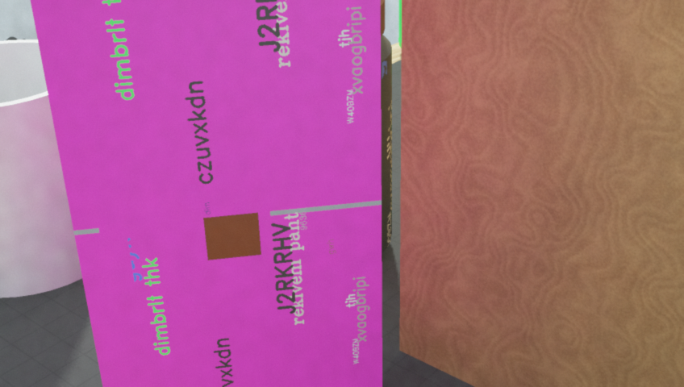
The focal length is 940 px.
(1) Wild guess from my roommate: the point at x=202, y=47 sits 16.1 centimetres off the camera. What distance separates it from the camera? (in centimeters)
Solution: 18.1 centimetres
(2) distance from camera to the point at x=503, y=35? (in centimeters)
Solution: 23.8 centimetres
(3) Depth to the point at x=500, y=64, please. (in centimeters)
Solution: 24.2 centimetres
